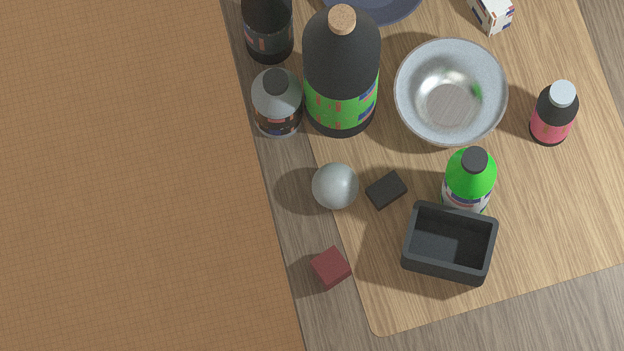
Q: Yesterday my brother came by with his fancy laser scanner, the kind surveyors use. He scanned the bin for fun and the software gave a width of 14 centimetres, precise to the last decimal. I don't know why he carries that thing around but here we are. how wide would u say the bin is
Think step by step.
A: True size = 14.0 cm (from the question)
There's nothing to calculate: the width is 14.0 cm.
